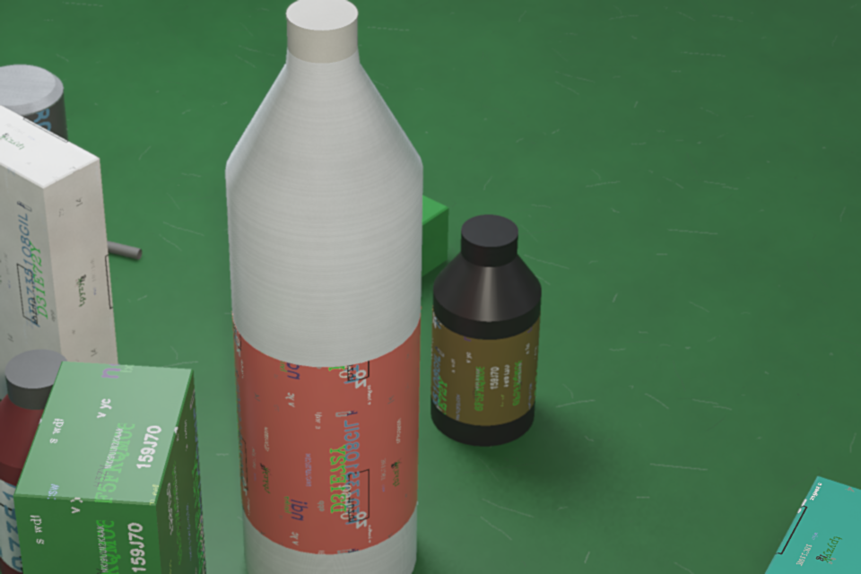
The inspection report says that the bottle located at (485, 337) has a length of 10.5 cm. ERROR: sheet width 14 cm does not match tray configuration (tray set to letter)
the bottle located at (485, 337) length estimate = 10.5 cm
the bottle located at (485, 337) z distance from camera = 88.1 cm
